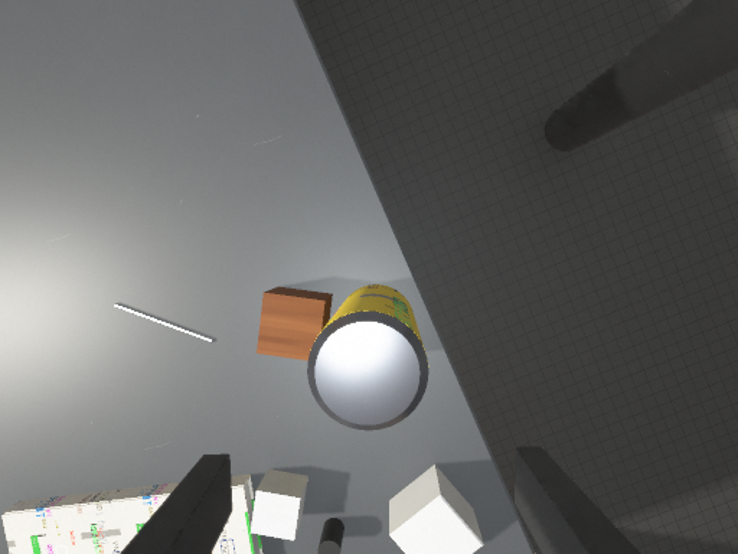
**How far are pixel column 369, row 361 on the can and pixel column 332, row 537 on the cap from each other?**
19.1 cm

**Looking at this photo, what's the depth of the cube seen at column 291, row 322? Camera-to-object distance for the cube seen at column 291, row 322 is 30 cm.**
30 cm

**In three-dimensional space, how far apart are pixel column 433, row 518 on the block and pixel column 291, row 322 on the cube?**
15.5 cm

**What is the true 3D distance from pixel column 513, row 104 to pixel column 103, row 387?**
90.5 cm

